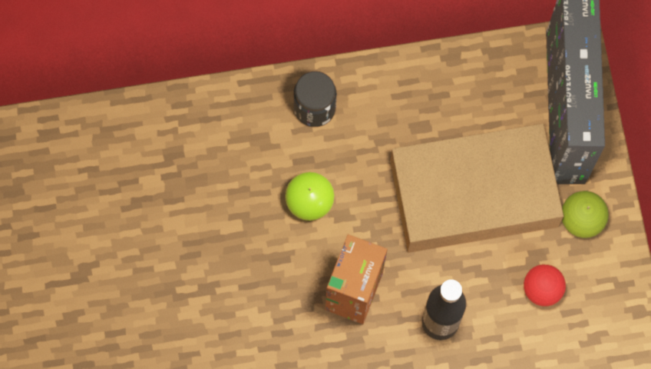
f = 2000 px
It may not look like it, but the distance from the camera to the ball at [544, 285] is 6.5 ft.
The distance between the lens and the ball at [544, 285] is 6.5 ft.
